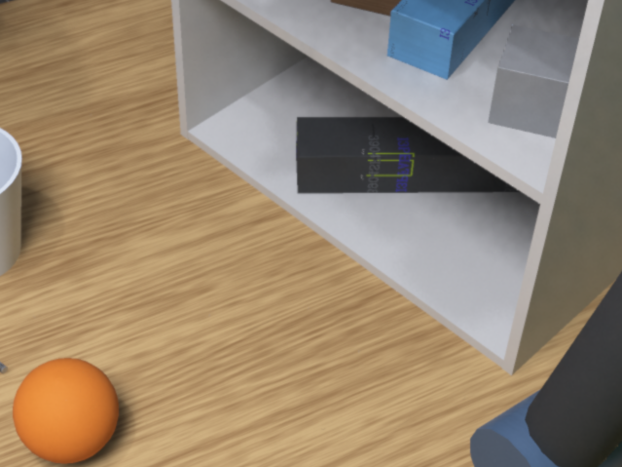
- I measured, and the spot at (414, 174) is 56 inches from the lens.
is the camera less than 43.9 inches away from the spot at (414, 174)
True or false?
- false
